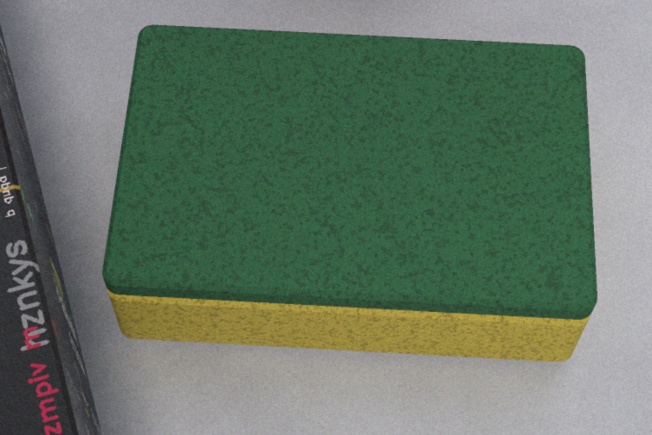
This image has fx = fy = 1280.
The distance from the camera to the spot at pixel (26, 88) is 29.7 centimeters.
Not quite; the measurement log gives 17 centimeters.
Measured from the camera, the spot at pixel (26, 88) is 17 centimeters away.
